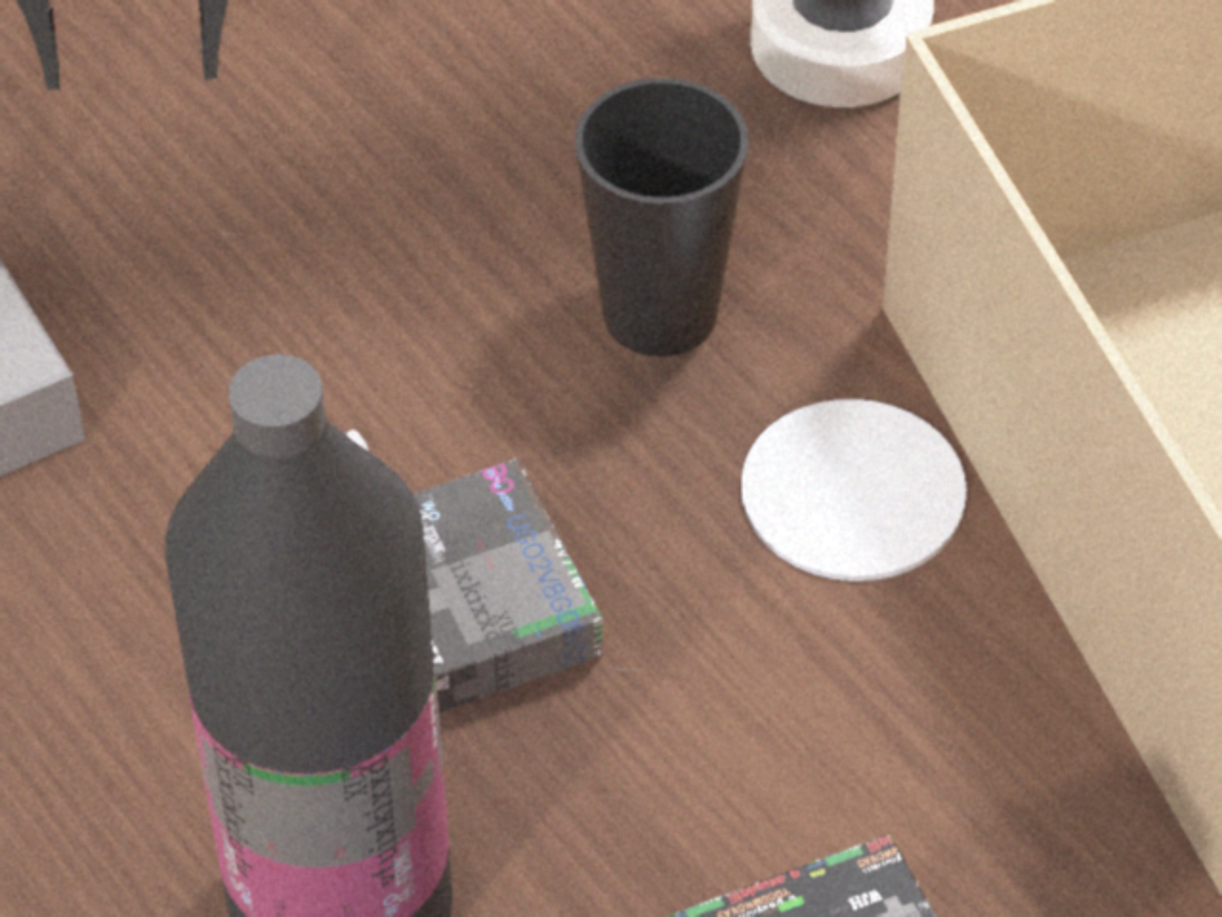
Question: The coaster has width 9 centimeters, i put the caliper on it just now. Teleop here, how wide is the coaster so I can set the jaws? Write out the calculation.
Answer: Real size = 9.0 cm (from the question)
So the width is 9.0 cm.
